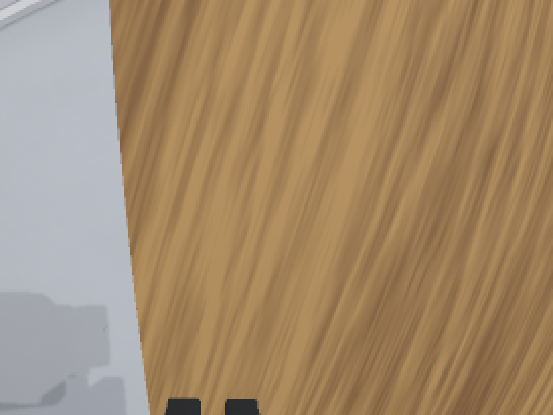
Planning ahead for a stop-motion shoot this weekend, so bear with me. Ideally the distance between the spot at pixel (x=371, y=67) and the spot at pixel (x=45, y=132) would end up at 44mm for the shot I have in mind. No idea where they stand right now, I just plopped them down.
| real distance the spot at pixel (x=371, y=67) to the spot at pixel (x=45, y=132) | 130mm. |
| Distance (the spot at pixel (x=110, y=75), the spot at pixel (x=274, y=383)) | 147mm. |
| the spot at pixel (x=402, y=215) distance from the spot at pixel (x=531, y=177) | 68mm. |
